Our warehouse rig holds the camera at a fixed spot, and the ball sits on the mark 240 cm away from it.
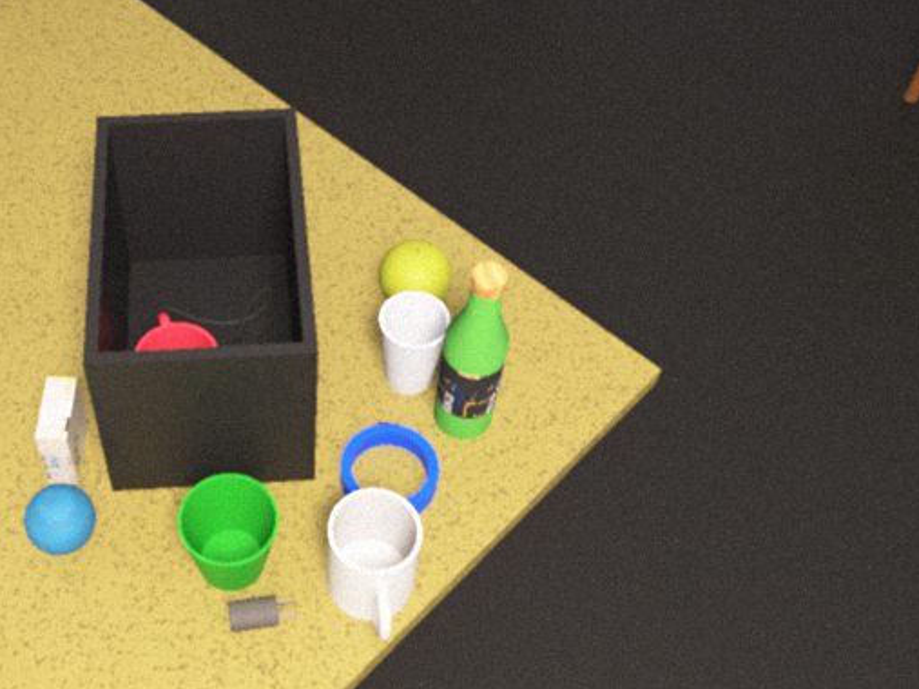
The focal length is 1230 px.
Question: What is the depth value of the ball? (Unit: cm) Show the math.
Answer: Depth ≈ 240.0 cm (given)
Answer: 240.0 cm
